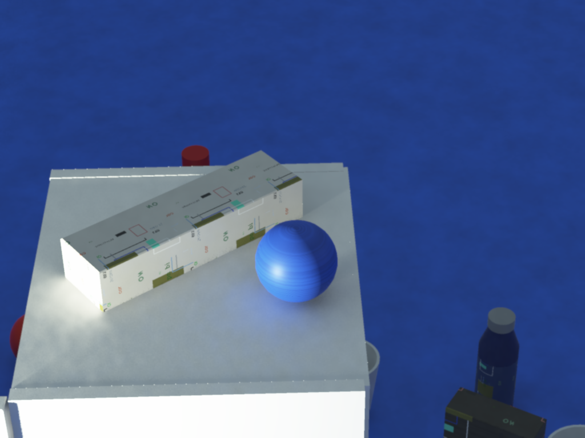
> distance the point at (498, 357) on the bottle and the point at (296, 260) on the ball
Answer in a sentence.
From the point at (498, 357) on the bottle to the point at (296, 260) on the ball it is 69 centimeters.
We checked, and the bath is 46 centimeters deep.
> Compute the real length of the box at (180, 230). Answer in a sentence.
The overall length of the box at (180, 230) works out to 18 centimeters.
